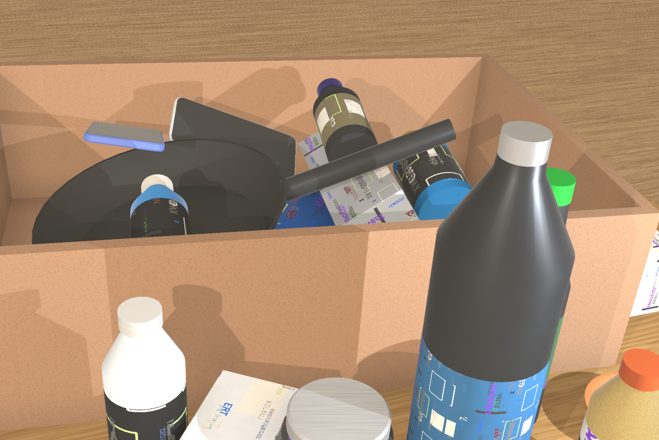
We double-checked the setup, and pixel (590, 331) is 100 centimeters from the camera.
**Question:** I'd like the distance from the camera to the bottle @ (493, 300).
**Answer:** It's 65.5 centimeters away.

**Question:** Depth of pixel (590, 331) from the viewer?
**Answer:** No need to estimate: it's 100 centimeters.

